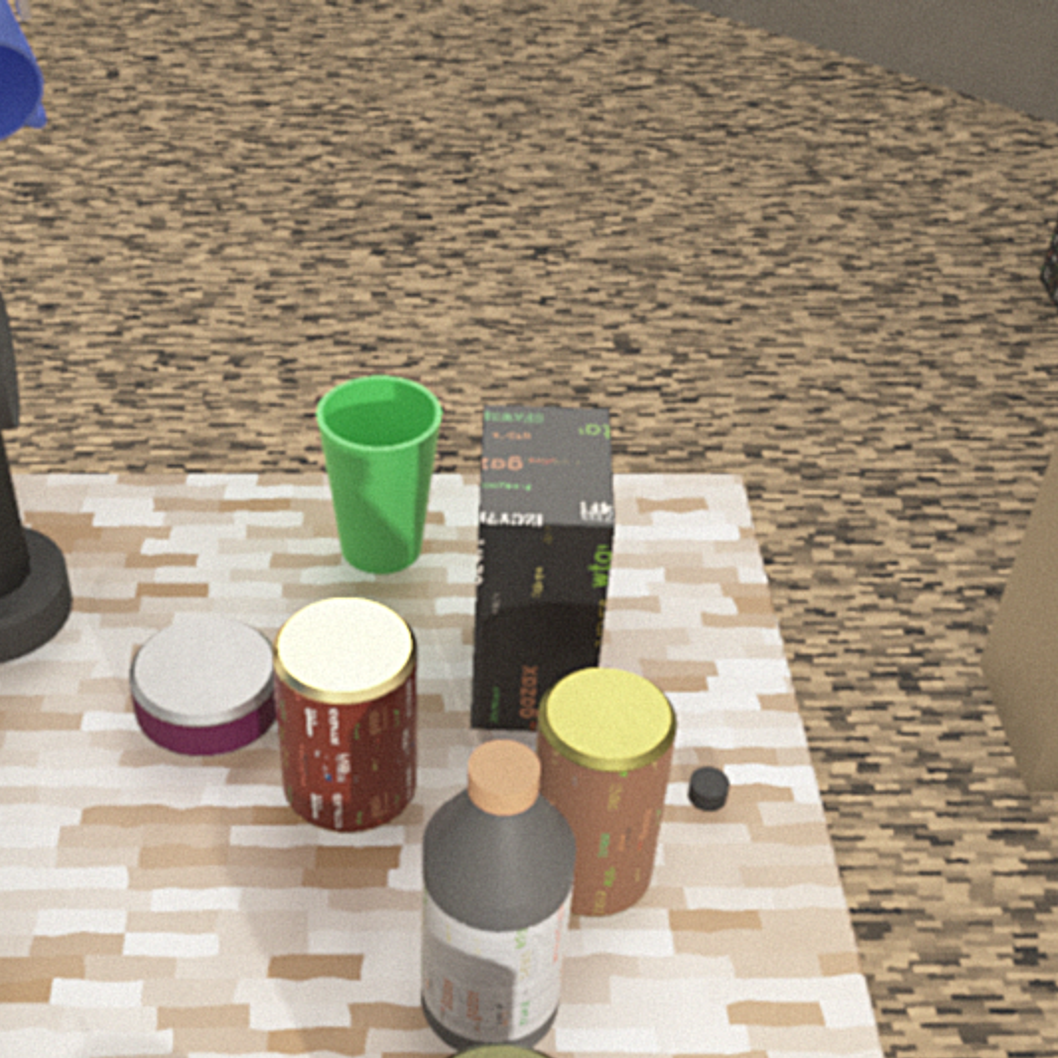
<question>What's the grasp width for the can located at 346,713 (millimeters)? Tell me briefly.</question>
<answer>Roughly 70 millimetres.</answer>
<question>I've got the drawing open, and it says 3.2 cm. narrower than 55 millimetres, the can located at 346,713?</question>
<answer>yep</answer>
